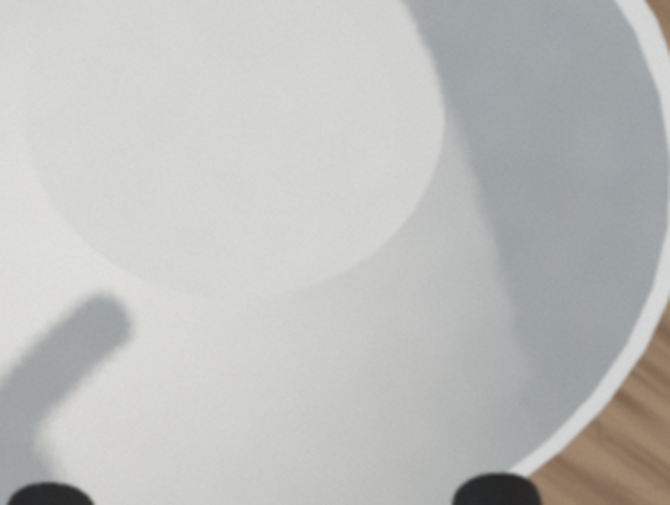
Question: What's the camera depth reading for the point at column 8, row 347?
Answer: Depth: 21.4 centimeters.

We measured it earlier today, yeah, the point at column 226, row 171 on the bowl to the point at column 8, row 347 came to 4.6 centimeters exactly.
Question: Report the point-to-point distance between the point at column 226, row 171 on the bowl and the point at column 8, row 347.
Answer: 4.6 centimeters

